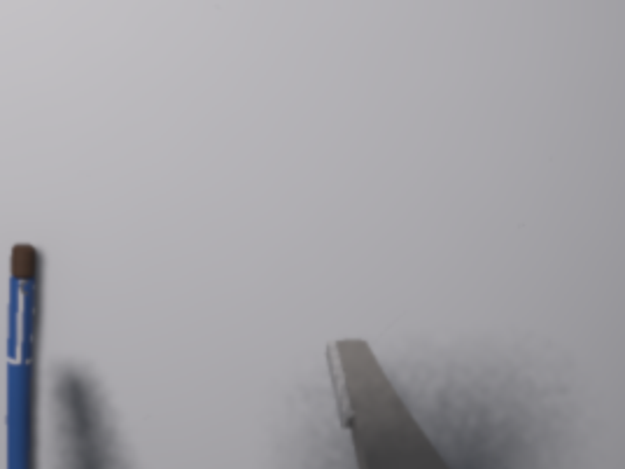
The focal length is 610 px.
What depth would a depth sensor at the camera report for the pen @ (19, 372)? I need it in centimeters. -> 15.4
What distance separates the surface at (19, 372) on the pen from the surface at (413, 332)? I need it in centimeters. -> 11.9
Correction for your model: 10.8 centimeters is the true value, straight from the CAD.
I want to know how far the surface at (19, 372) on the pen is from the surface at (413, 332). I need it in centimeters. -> 10.8
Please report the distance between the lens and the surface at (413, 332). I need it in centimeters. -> 17.4
